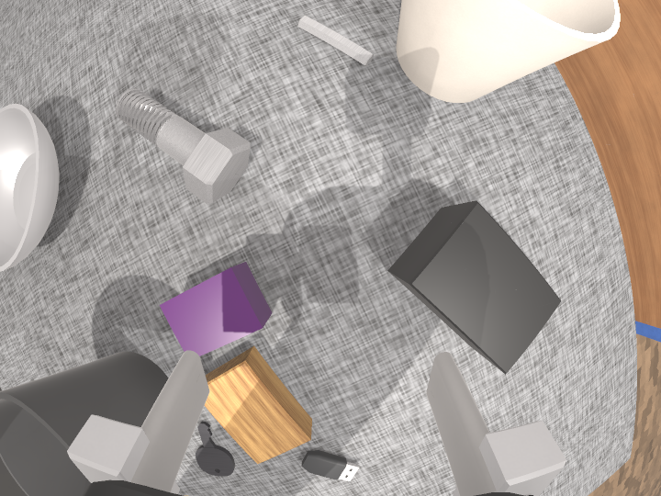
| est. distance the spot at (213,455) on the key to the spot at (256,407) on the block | 7 centimeters |
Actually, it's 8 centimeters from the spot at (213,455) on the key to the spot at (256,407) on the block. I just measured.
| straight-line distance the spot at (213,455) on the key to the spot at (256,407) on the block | 8 centimeters |
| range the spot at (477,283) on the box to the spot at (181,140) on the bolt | 17 centimeters |
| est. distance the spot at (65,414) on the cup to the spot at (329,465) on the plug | 17 centimeters |
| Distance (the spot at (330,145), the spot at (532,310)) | 15 centimeters |
